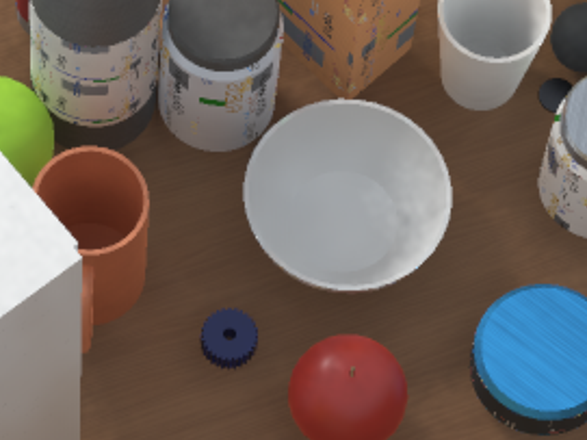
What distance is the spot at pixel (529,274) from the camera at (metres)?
2.35
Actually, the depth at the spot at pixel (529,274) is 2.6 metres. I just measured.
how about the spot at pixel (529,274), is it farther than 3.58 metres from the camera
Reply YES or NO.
NO
